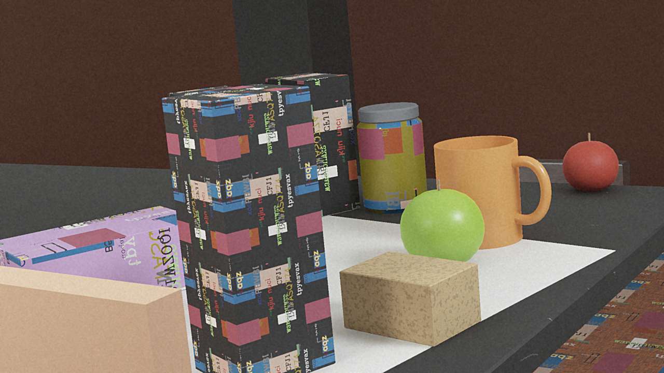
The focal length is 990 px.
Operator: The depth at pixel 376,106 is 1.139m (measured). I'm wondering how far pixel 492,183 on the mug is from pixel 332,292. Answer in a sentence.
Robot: It comes to 0.194m.
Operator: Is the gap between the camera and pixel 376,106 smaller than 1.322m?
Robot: Yes.
